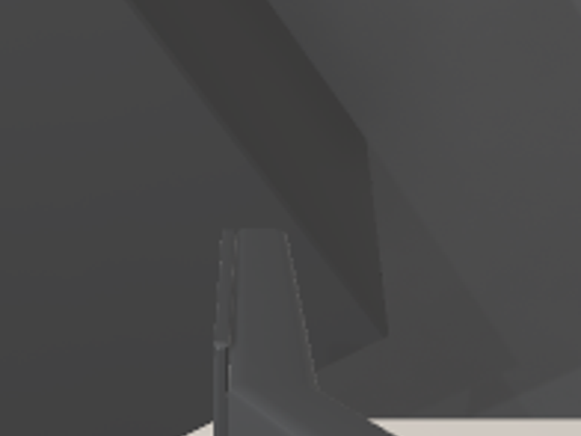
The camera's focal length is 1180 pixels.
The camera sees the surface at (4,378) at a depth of 24.4 centimeters.
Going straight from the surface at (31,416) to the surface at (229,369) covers 17.7 centimeters.
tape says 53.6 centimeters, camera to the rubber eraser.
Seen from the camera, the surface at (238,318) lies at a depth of 8.6 centimeters.
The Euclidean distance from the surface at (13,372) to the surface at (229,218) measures 5.9 centimeters.
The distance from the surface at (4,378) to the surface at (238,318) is 16.9 centimeters.
